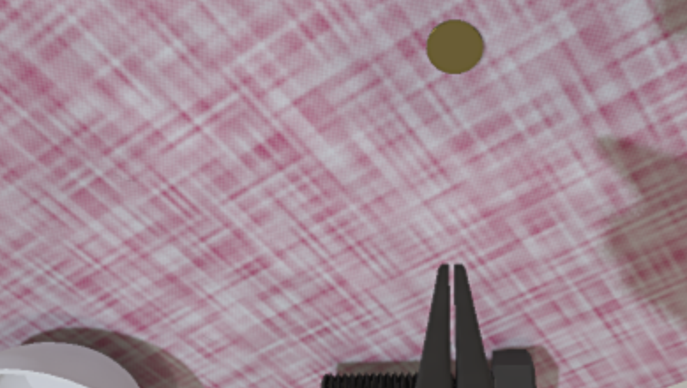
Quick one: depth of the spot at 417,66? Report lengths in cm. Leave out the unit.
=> 20
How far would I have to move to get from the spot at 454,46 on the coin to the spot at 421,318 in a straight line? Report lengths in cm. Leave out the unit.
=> 13
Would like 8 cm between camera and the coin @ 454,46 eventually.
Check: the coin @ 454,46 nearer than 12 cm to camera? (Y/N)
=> N.
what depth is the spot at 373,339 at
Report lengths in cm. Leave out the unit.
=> 28
